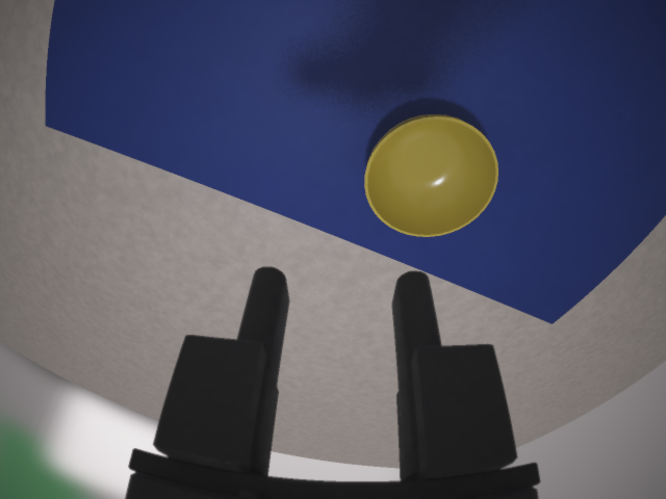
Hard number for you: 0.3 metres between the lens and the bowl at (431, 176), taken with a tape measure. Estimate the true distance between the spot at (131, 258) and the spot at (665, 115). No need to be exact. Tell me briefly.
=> Straight line: 1.66 metres.
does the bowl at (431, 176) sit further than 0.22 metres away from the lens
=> yes
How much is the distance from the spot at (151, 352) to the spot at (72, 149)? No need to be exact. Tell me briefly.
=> I get 1.39 metres.
